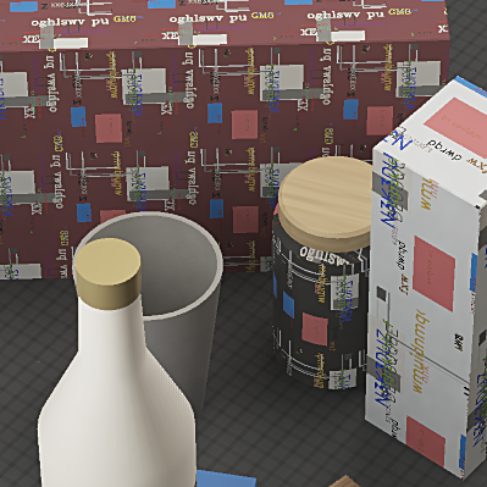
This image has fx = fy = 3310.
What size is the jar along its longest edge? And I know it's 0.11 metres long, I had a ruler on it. 0.11 metres
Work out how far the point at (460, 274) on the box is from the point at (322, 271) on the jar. 0.09 metres
